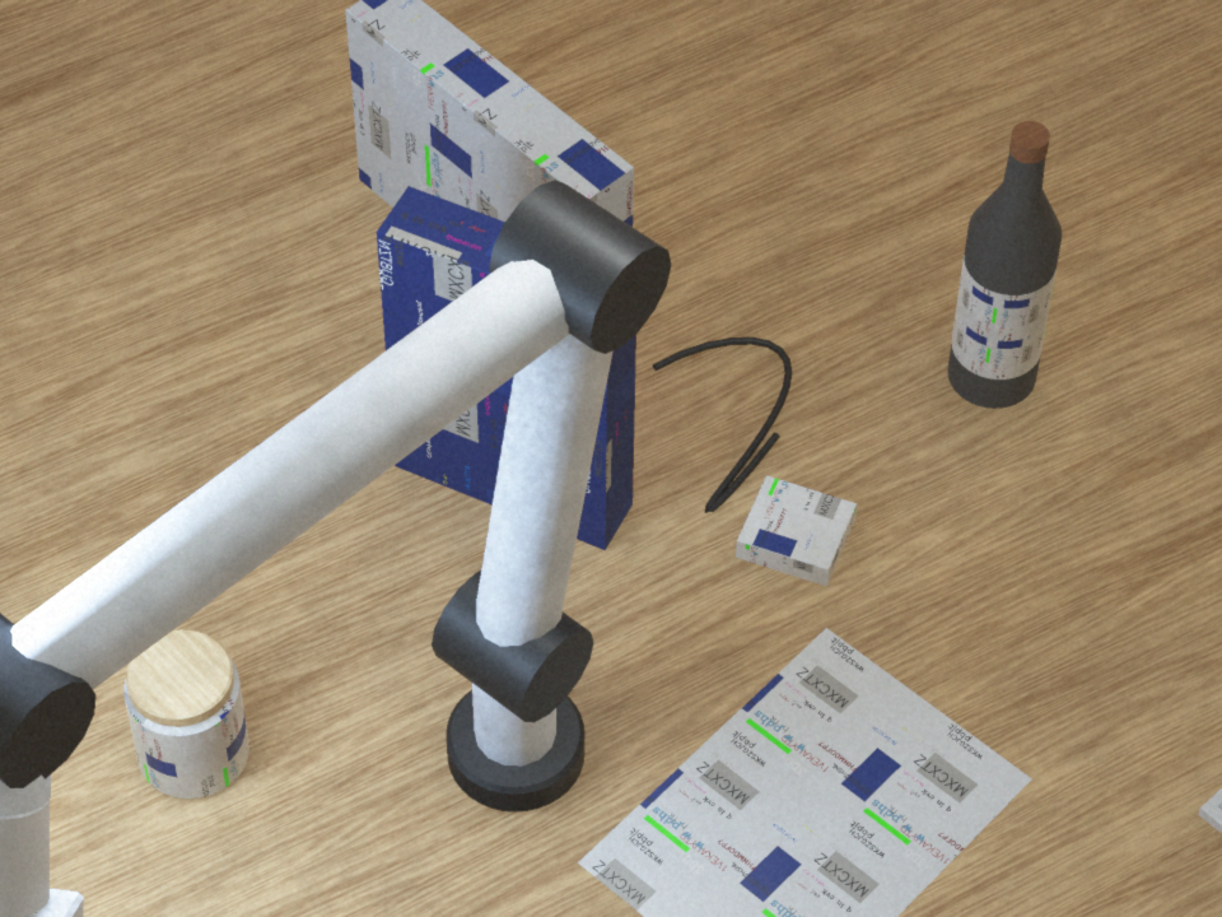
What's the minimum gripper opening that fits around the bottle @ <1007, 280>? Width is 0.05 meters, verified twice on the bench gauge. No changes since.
Using the given value, 0.05 meters.
